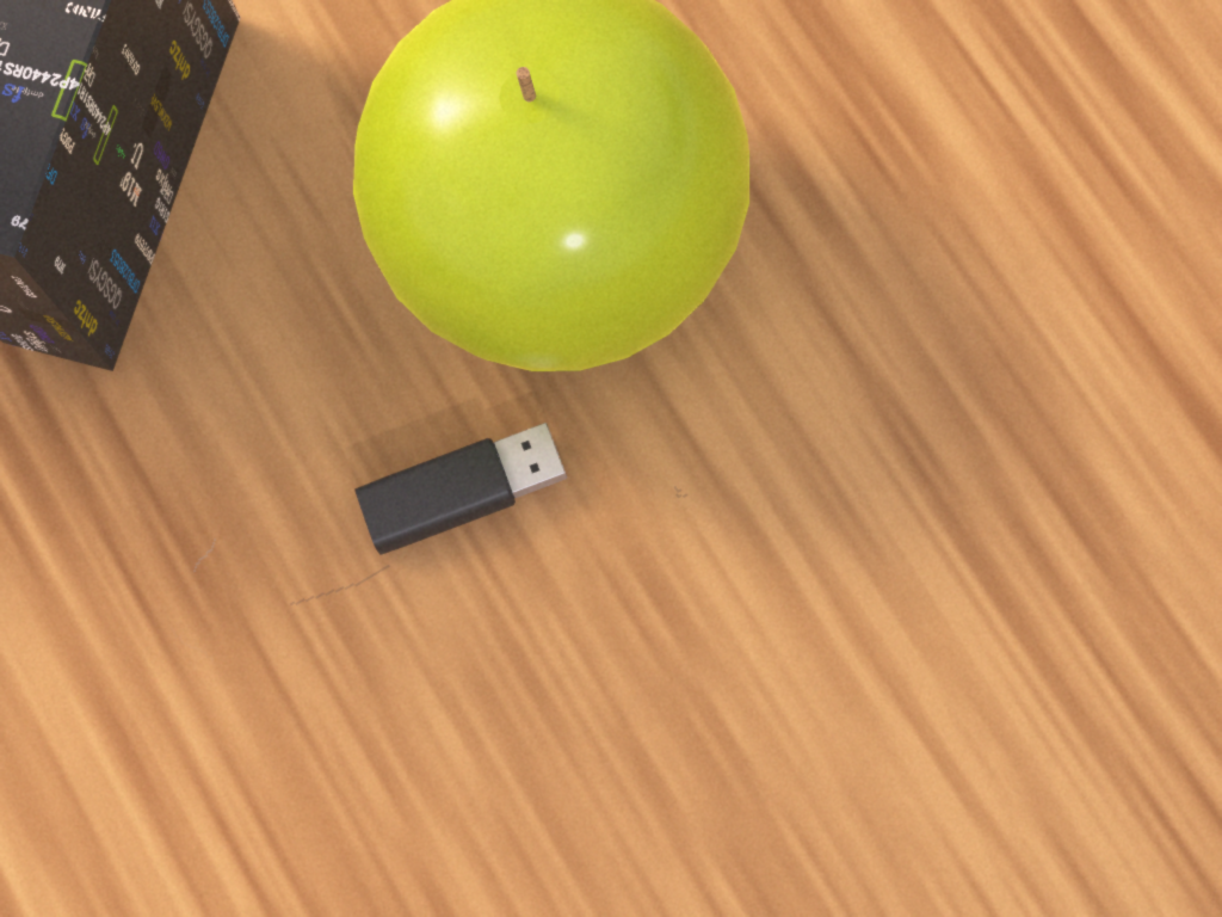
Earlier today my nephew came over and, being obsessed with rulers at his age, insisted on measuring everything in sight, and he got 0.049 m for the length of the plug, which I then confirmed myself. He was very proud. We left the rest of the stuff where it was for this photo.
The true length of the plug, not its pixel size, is 0.049 m.
